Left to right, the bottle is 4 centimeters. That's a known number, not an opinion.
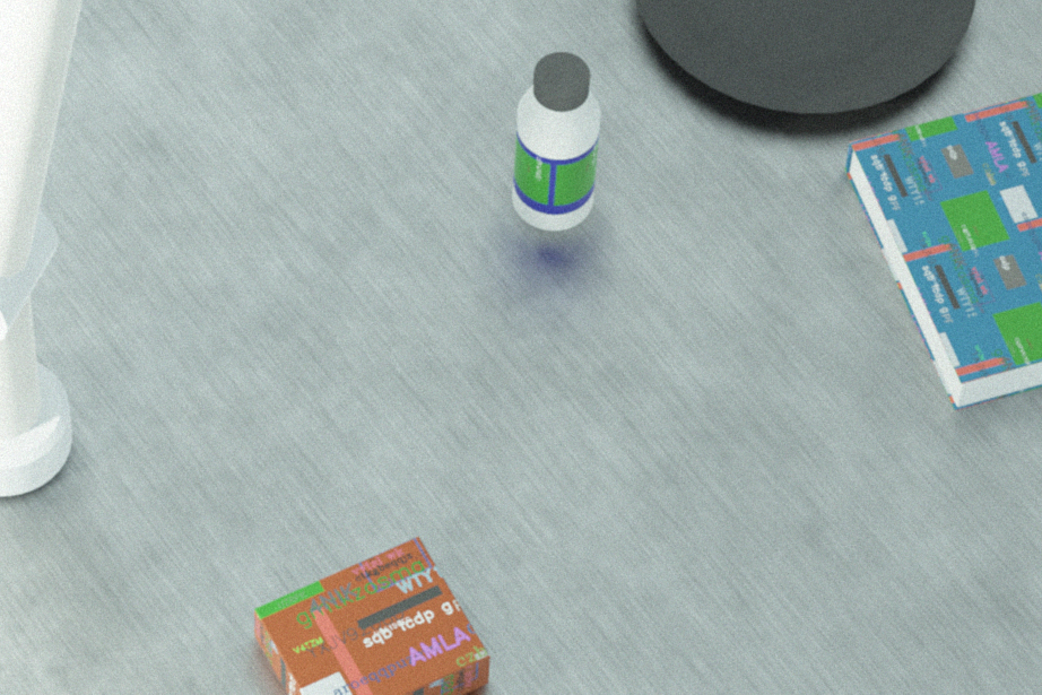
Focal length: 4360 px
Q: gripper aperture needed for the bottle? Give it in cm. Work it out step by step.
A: True size ≈ 4.0 cm (as stated)
Answer: 4.0 cm
